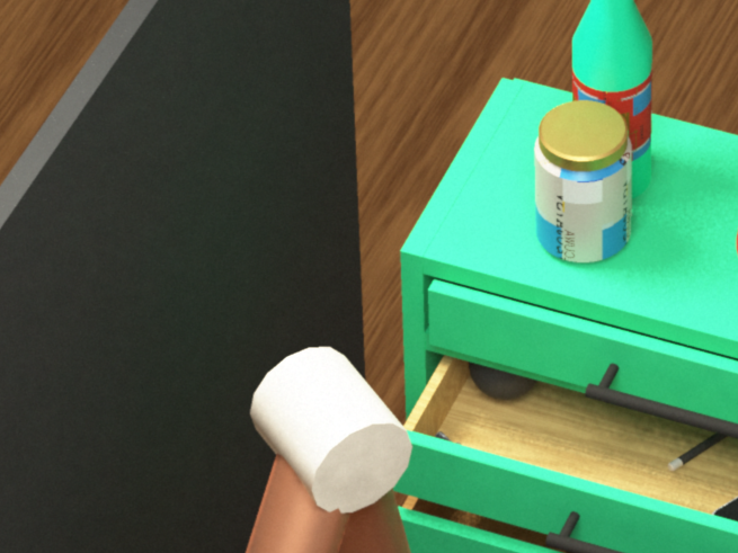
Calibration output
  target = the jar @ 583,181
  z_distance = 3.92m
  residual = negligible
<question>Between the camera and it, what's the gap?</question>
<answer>3.92m.</answer>
